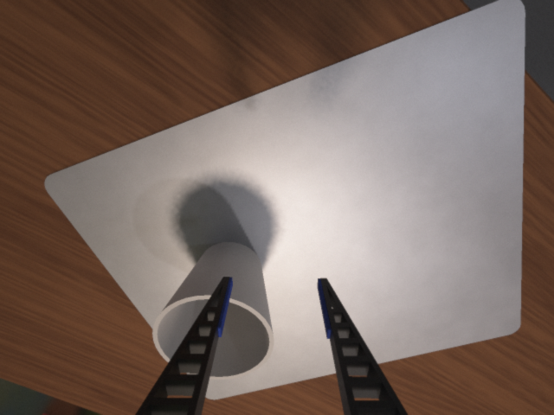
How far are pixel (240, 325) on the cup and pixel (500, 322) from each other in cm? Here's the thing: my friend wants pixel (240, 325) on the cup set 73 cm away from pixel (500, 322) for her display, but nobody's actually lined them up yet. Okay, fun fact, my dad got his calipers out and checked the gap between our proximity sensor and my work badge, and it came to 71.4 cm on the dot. 25.4 cm
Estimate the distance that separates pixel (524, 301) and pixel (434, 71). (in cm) 23.6 cm
